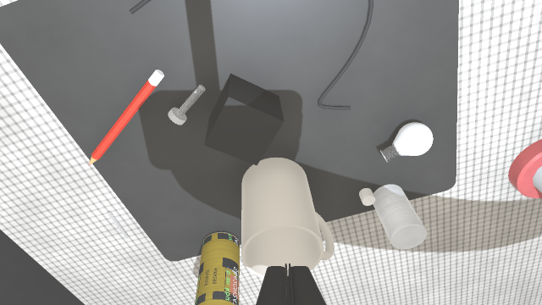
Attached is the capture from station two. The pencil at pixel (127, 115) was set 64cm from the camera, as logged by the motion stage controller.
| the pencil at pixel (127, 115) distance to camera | 64cm |
